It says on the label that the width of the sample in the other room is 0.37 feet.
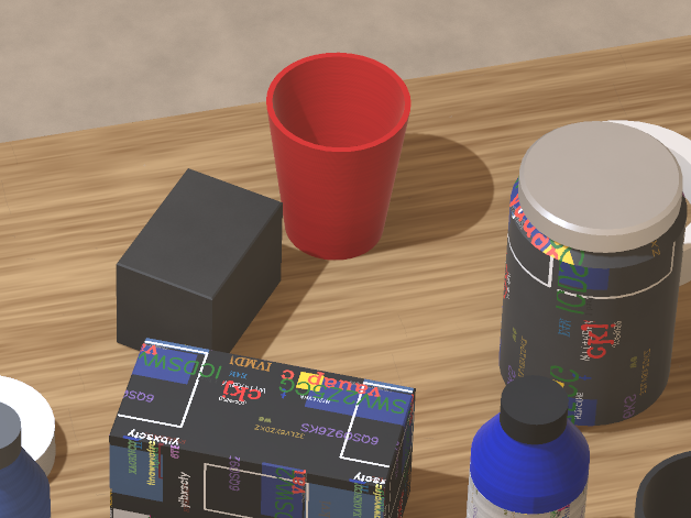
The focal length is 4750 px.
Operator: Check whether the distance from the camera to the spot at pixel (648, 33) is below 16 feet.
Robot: yep
